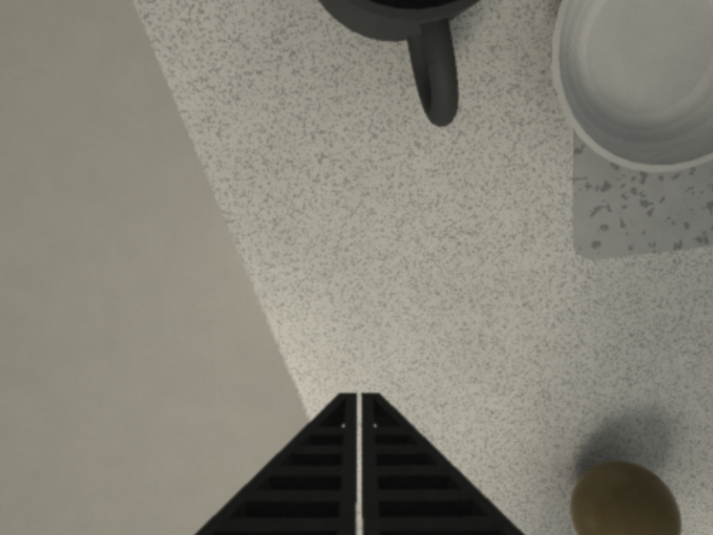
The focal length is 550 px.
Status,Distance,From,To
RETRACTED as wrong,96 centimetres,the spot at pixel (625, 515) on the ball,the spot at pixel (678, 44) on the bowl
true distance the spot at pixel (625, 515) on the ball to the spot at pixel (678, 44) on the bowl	23.2 centimetres
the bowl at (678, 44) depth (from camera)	25.3 centimetres
